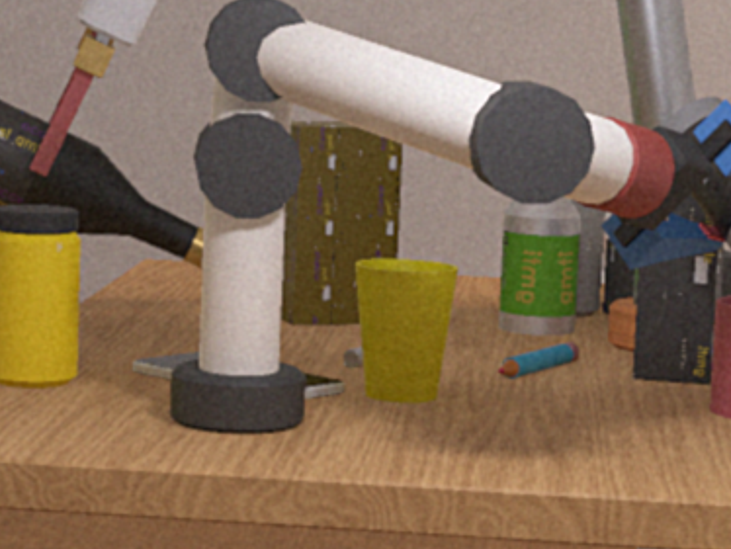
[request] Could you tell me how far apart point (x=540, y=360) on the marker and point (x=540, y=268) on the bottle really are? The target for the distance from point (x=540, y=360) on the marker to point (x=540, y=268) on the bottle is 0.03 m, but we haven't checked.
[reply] 0.2 m
